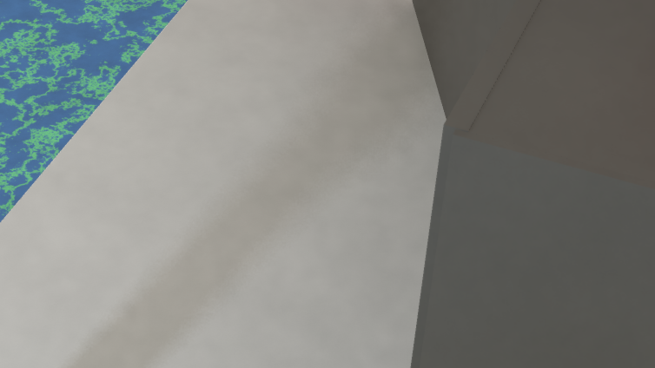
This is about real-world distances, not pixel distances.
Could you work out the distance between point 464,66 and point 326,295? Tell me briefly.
The distance from point 464,66 to point 326,295 is 8.3 inches.
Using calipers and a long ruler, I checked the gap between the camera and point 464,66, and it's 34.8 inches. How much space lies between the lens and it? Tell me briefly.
Along the camera's viewing axis, point 464,66 is 34.8 inches out.
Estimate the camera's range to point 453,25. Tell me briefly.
The range from the camera to point 453,25 is 36.3 inches.
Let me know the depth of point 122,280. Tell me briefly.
Along the camera's viewing axis, point 122,280 is 31.2 inches out.
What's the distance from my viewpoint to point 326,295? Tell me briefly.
The depth at point 326,295 is 31.2 inches.
